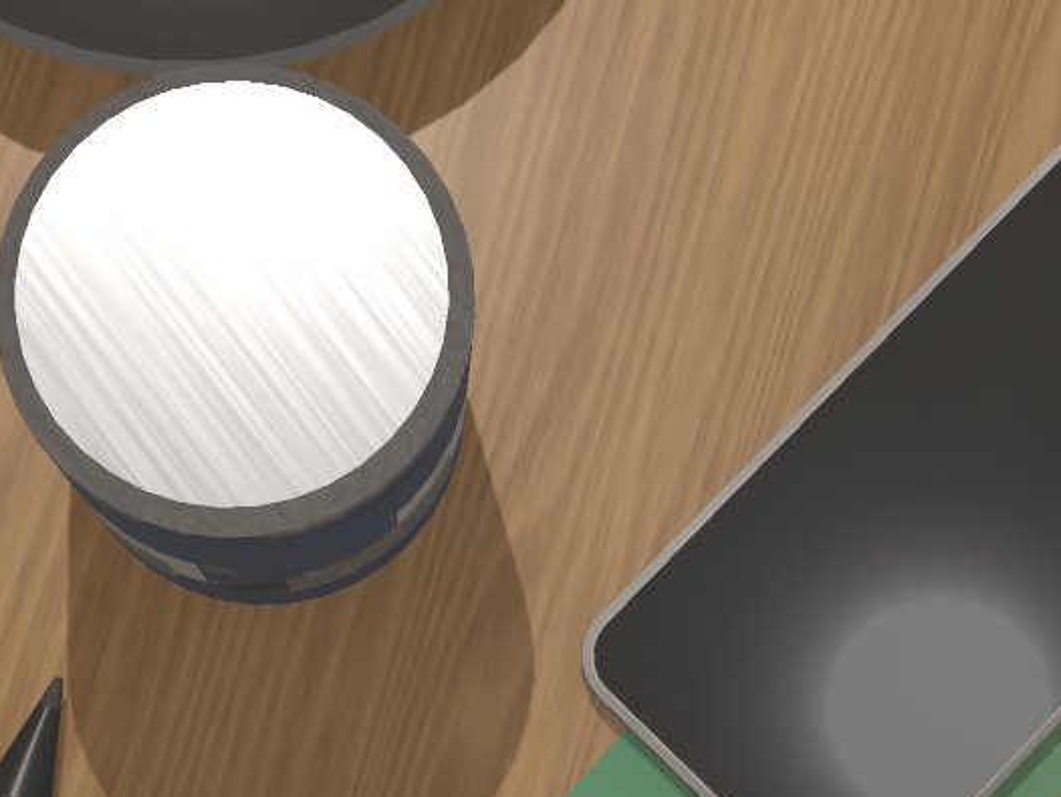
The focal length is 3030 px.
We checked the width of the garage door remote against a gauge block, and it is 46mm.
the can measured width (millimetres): 73
